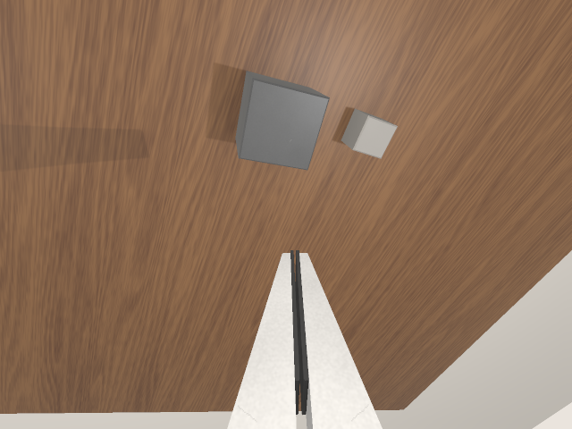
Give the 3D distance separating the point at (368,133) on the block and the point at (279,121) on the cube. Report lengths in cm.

7.6 cm

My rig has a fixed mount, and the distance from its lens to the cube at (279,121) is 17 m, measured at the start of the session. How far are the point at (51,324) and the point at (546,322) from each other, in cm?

283.6 cm

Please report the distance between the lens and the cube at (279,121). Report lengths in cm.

I think there's been a mix-up: it looks like 17 cm, not 17 m.

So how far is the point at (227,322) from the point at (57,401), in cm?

23.2 cm

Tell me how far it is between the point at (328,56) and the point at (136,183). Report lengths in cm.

17.4 cm

